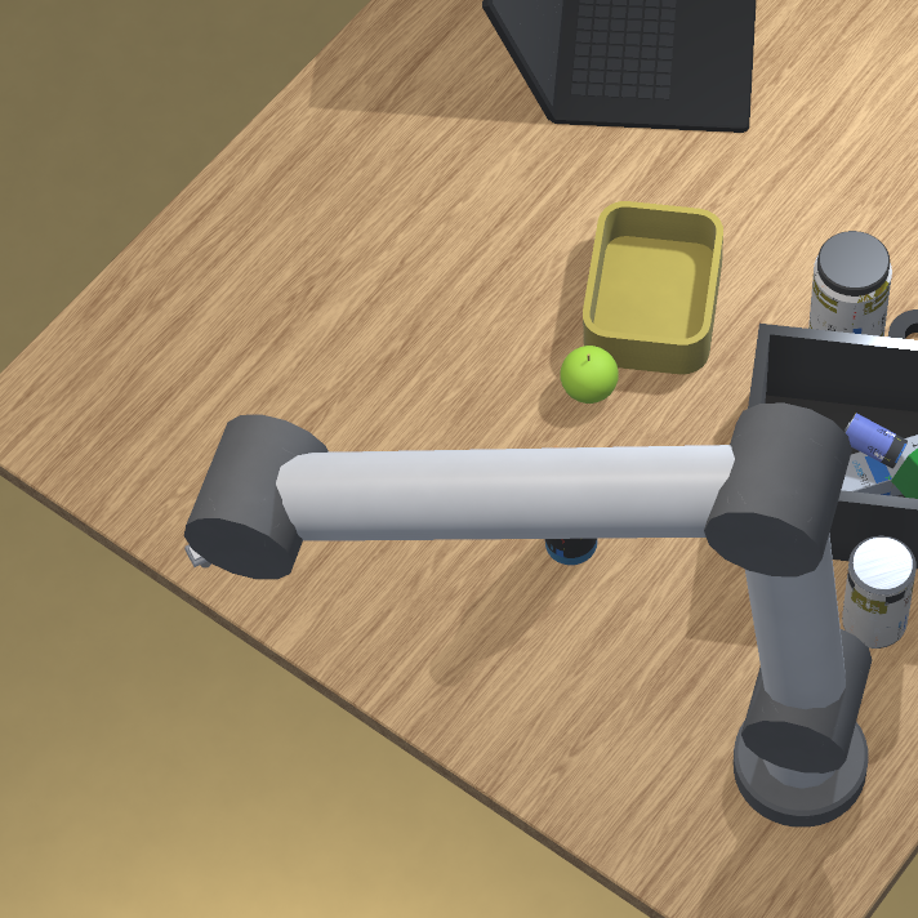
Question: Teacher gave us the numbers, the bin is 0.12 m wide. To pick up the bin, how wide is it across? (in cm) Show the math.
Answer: Actual span: about 12.0 cm (as stated)
No estimate is needed, so the answer is 12.0 cm.
